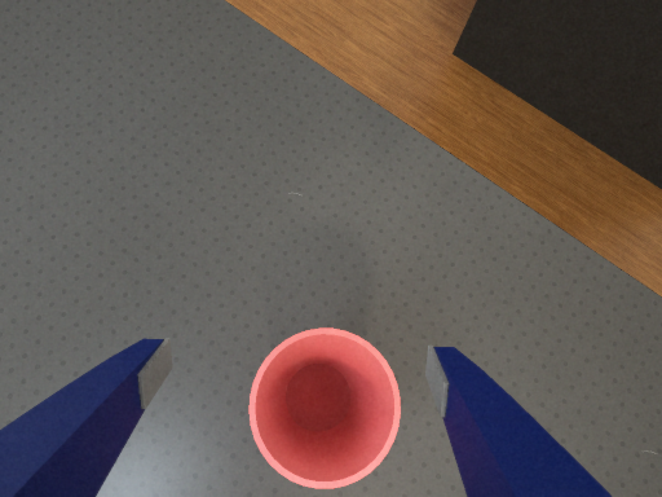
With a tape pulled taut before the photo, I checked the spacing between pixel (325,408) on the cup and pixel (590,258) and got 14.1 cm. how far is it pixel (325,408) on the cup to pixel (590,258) 14.1 cm
